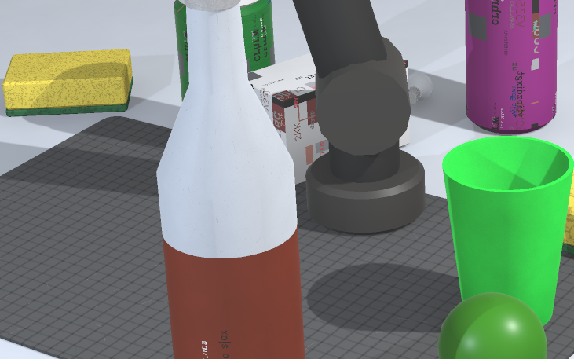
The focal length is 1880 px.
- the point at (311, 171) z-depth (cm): 137.9
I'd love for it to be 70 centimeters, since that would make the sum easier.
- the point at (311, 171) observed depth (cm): 137.9
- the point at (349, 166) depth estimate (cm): 135.5
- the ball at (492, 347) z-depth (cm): 111.2
